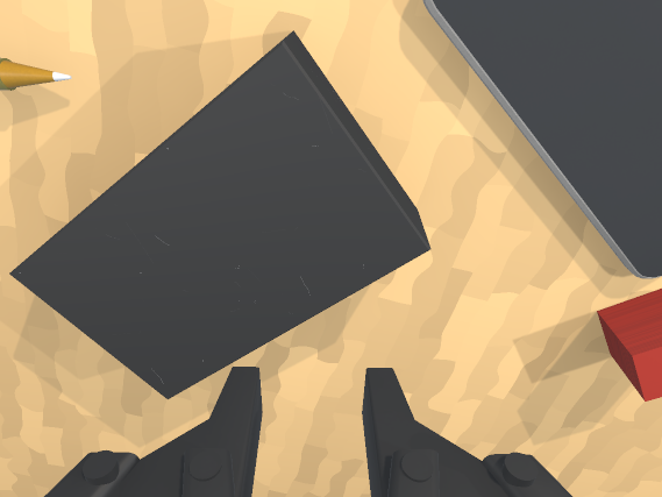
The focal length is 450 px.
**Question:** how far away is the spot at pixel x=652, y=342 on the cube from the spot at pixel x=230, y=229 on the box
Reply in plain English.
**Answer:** I'd say 0.176 m.

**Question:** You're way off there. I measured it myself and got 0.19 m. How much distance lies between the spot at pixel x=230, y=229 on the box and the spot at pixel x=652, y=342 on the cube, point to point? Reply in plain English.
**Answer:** I'll go with the given 0.19 m.

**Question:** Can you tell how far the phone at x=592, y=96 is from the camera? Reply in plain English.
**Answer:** The camera is 0.172 m from the phone at x=592, y=96.

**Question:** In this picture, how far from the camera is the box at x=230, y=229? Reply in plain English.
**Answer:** It's 0.17 m away.

